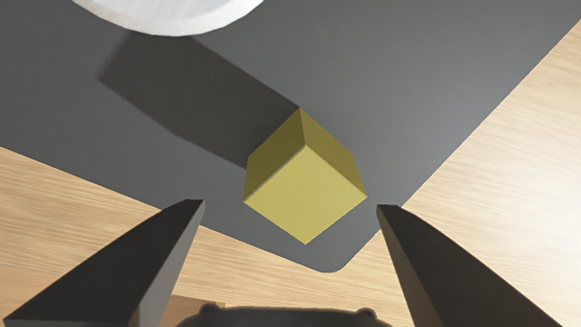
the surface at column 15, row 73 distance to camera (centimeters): 20.3
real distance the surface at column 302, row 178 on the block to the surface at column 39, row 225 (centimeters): 21.5
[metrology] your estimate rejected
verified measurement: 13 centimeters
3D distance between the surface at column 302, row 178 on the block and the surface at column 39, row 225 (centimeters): 13
